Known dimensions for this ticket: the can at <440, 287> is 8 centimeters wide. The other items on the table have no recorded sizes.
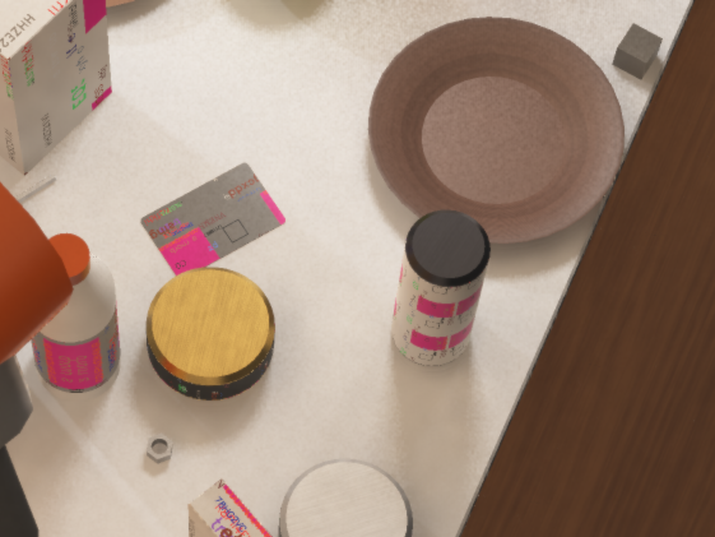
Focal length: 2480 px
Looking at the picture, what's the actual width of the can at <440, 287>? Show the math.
True span = 8.0 cm (your figure)
There's nothing to calculate: the width is 8.0 cm.
